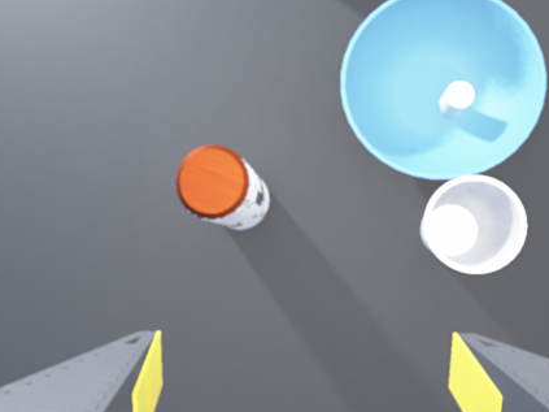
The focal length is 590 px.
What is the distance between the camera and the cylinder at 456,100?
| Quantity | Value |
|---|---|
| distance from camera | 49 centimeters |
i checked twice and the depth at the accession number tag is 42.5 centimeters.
49 centimeters from the camera.
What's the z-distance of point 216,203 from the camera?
That's 41 centimeters.
